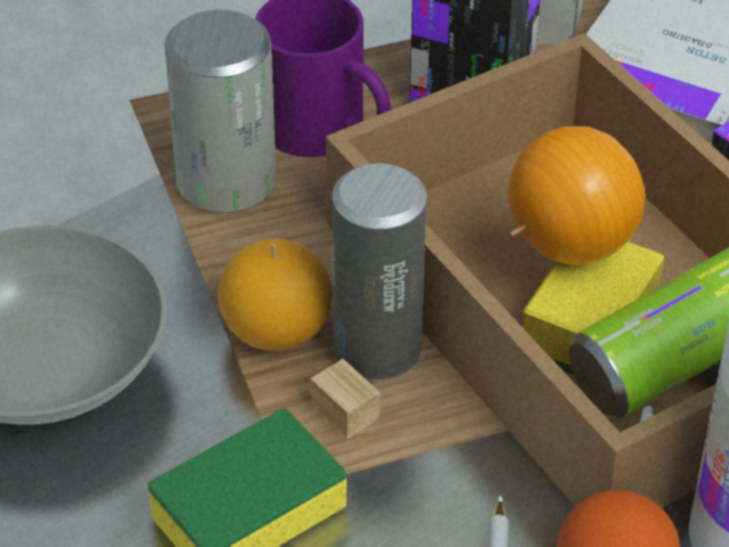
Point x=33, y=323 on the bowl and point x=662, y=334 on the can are 391mm apart.
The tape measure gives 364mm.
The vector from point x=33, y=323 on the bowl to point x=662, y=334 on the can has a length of 364mm.
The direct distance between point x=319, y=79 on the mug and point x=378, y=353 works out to 199mm.
